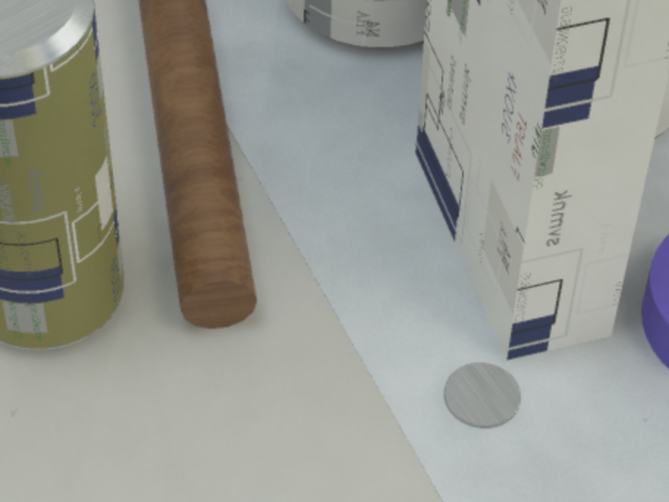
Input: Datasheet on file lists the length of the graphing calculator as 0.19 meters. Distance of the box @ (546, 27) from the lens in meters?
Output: Roughly 0.493 meters.
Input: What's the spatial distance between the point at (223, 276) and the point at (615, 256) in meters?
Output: Roughly 0.122 meters in a straight line.
